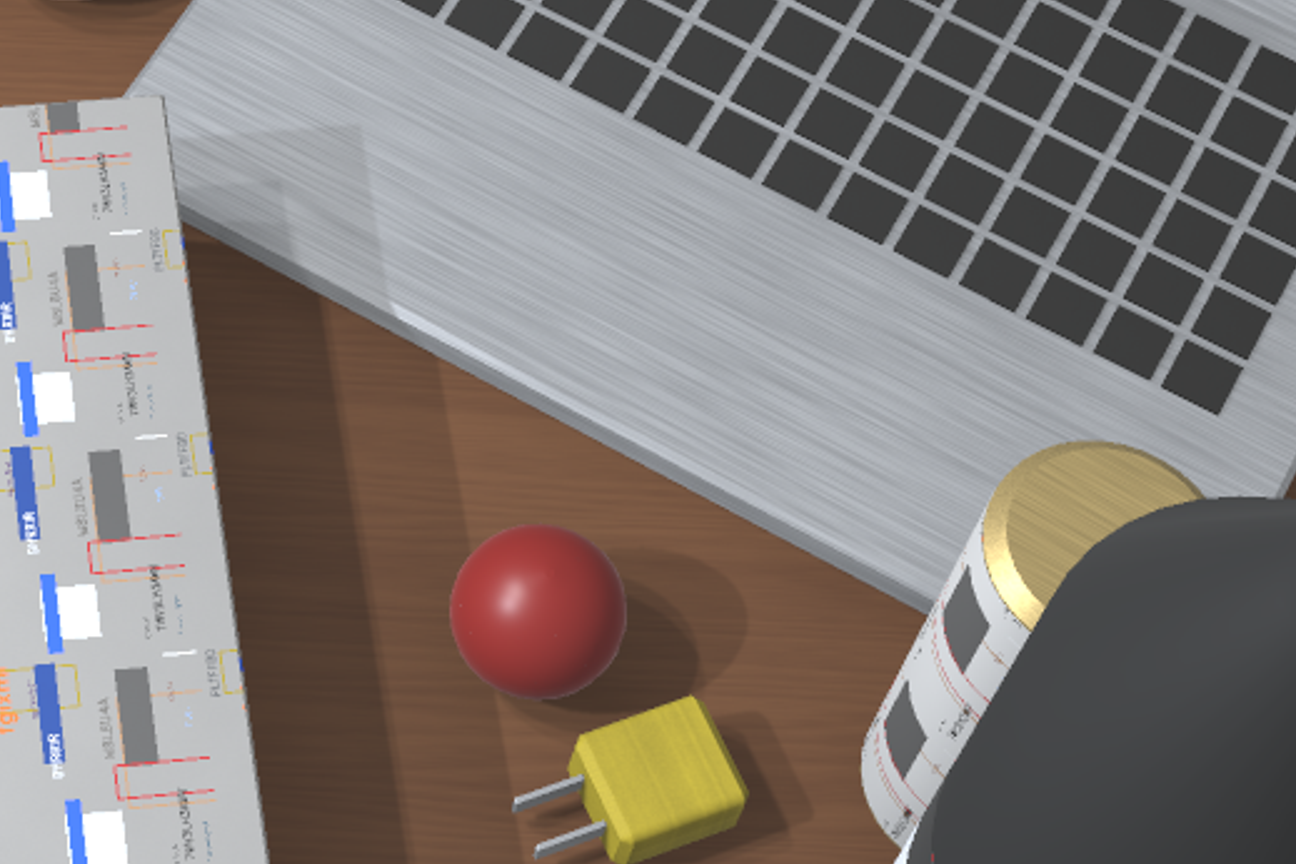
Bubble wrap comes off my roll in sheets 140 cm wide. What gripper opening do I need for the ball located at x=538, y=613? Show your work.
Distance ≈ 88.2 cm
Endpoints: (450, 611), (625, 611)
Size in pixels = 625 − 450 = 175 px
Focal length ≈ 3690 px
Actual size = distance × size in pixels ÷ focal length = 88.2 × 175 ÷ 3690 = 4.2 cm
